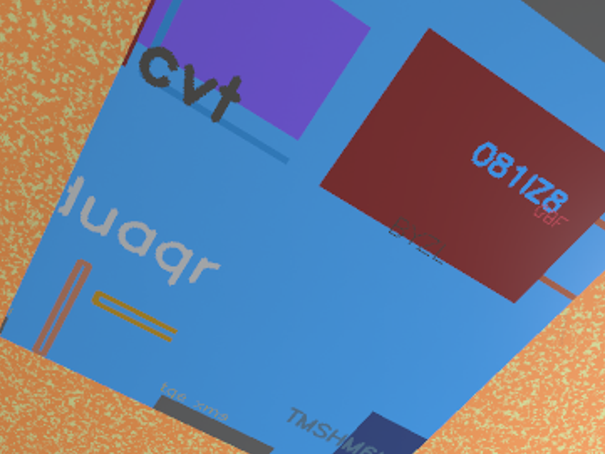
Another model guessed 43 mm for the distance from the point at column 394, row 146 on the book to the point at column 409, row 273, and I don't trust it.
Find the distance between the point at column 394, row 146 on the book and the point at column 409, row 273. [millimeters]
approximately 34 mm
